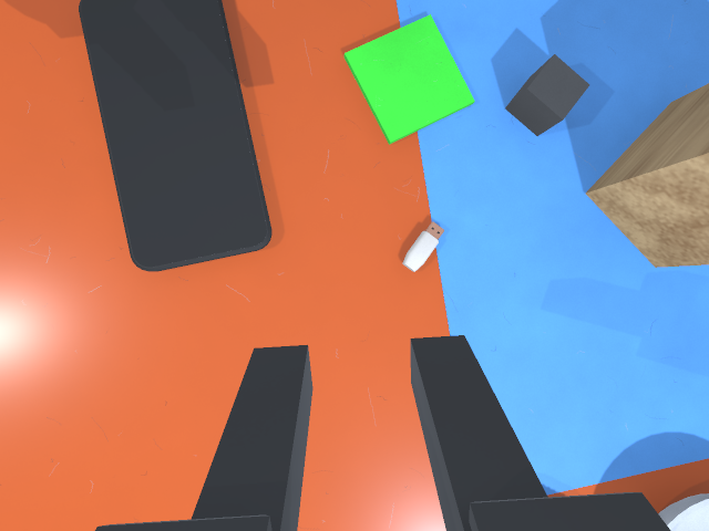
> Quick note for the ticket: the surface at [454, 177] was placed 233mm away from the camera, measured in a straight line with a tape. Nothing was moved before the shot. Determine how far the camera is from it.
233mm
